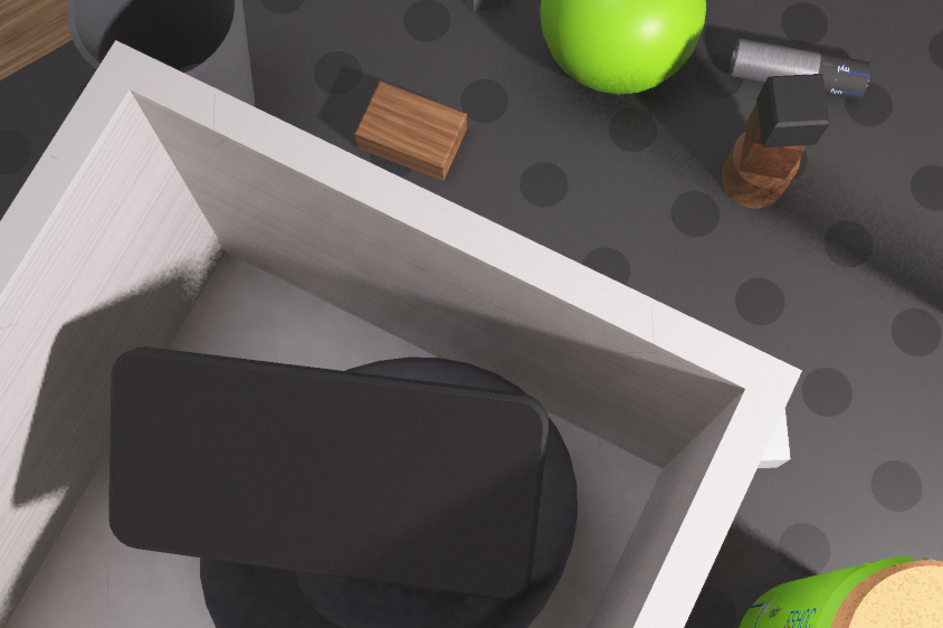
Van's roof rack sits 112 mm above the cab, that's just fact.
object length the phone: 158 mm
